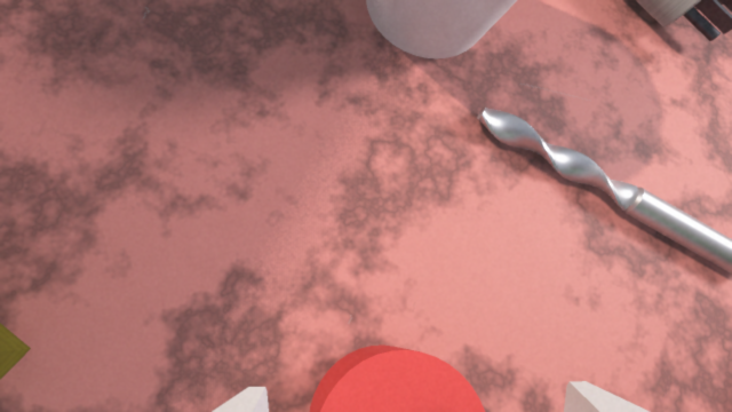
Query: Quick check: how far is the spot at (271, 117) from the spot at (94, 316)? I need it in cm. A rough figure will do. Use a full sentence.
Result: The 3D distance between the spot at (271, 117) and the spot at (94, 316) comes to 9 centimetres.
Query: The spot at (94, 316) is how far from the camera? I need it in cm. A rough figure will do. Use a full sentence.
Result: The distance from the camera to the spot at (94, 316) is 14 centimetres.
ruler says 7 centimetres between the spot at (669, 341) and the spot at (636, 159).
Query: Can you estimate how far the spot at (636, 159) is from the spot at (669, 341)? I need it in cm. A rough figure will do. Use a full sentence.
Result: The Euclidean distance from the spot at (669, 341) to the spot at (636, 159) measures 7 centimetres.
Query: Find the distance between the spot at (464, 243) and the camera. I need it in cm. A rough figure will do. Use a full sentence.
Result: The camera sees the spot at (464, 243) at a depth of 16 centimetres.
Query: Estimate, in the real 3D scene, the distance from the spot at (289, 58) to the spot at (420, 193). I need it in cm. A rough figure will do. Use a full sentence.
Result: A straight line from the spot at (289, 58) to the spot at (420, 193) would be 7 centimetres long.
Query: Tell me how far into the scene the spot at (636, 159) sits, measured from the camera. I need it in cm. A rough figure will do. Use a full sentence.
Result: The distance between the lens and the spot at (636, 159) is 18 centimetres.
